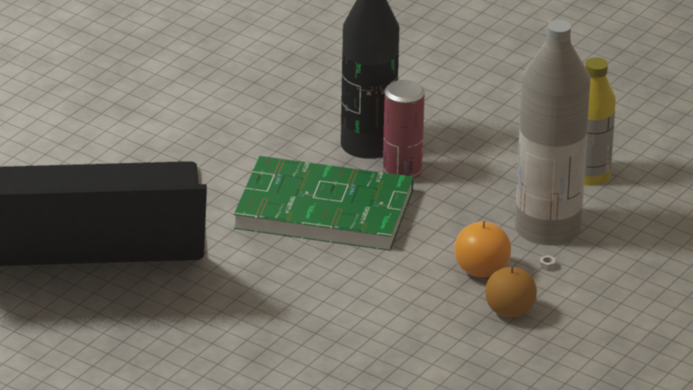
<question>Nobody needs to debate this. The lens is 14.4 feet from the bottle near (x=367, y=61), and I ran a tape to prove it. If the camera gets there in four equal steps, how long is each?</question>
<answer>3.6 feet</answer>
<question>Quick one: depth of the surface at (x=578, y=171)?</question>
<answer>Approx. 14 feet</answer>
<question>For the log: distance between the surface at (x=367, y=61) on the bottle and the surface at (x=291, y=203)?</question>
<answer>Approx. 0.6 feet</answer>
